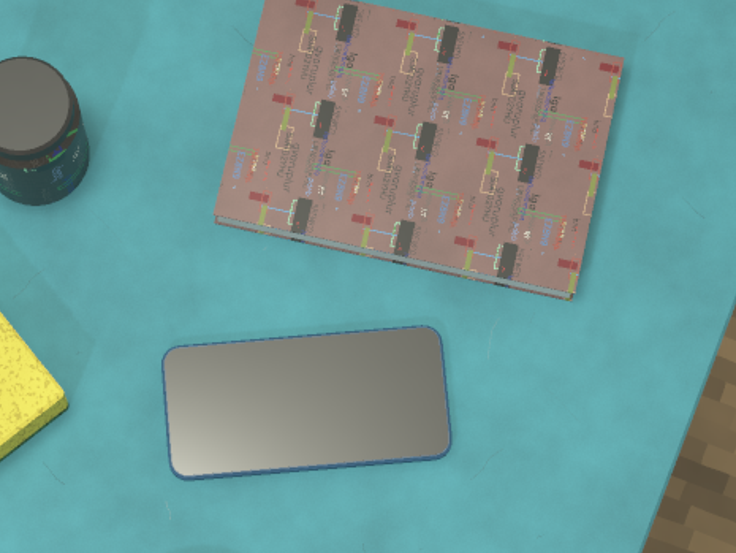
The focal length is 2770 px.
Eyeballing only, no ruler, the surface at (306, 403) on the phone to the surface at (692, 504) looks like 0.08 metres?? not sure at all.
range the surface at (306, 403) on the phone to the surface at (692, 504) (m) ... 0.89
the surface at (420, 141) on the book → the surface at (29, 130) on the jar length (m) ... 0.23
